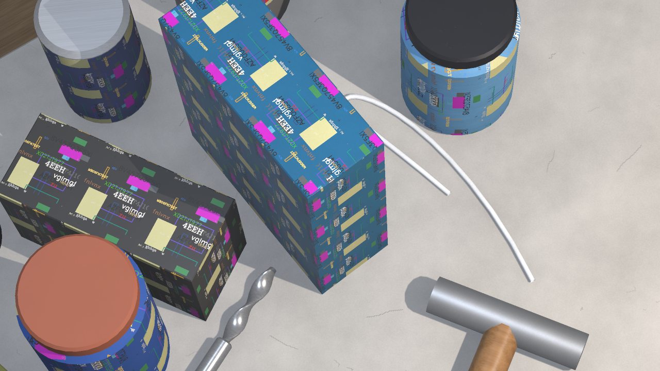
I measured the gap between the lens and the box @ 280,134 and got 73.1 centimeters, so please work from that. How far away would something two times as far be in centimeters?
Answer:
146.2 centimeters.
